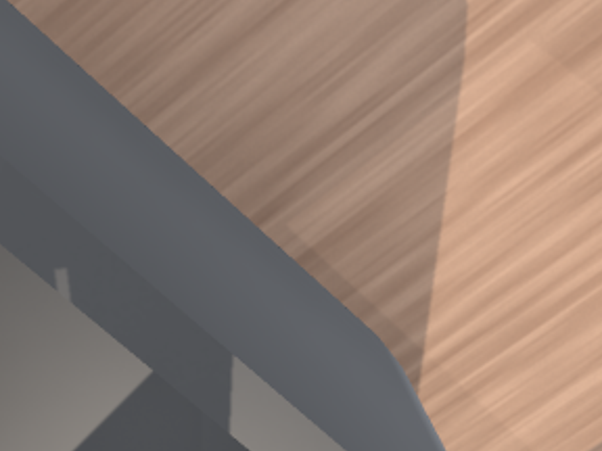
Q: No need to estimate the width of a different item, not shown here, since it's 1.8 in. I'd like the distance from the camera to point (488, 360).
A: 8.2 in.
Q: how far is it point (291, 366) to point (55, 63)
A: 2.7 in.
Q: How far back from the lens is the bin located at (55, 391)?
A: 7.6 in.
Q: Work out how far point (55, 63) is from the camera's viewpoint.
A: 6.5 in.
